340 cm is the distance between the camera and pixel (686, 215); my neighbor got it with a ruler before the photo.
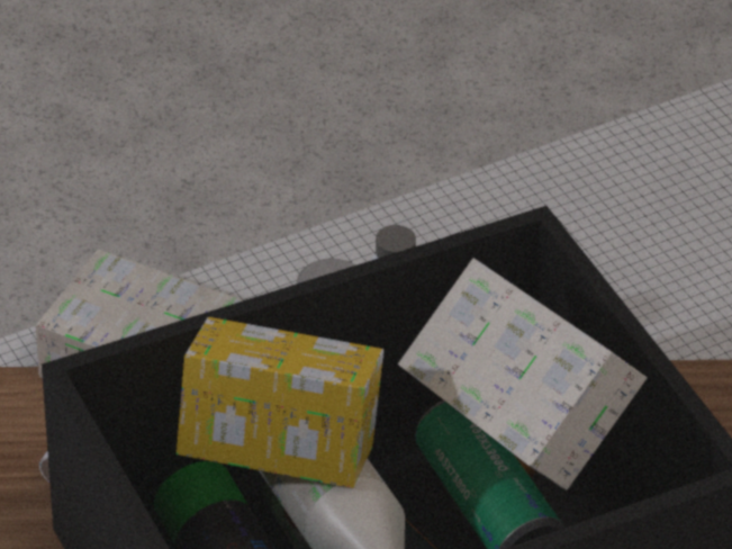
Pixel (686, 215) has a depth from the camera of 340 cm.
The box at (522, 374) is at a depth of 282 cm.
